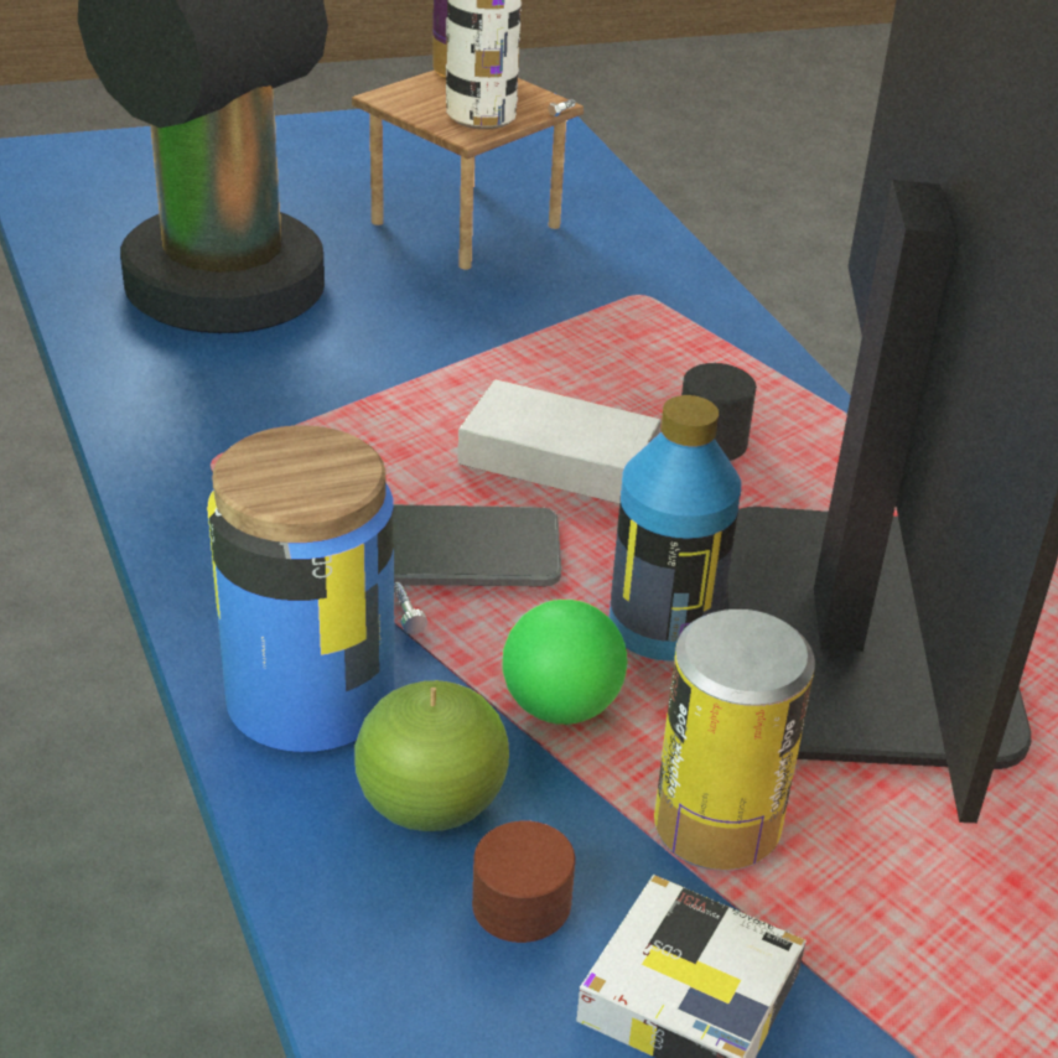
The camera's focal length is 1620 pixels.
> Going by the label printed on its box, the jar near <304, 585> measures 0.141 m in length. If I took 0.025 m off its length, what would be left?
0.116 m.
